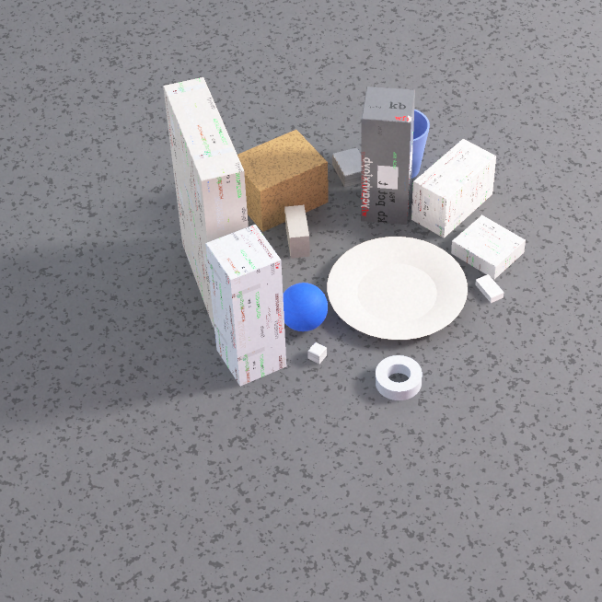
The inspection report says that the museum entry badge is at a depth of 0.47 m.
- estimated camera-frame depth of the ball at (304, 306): 1.91 m
